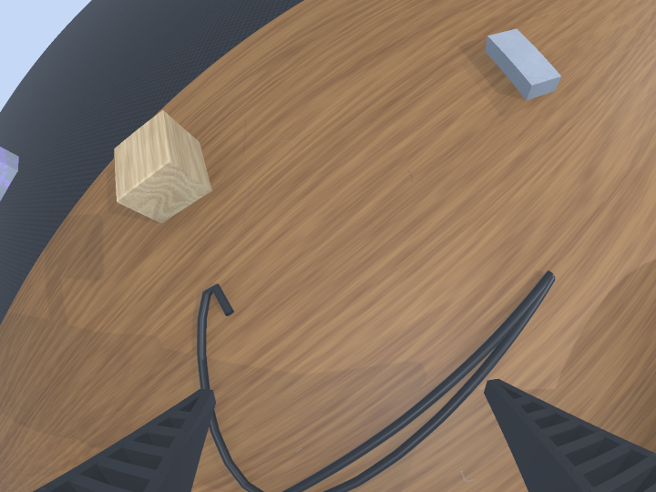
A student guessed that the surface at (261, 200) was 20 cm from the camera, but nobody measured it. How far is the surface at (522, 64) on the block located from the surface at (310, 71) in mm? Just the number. 125
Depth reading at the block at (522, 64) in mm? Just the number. 137
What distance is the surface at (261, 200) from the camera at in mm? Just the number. 169
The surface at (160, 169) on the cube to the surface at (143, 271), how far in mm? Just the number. 71
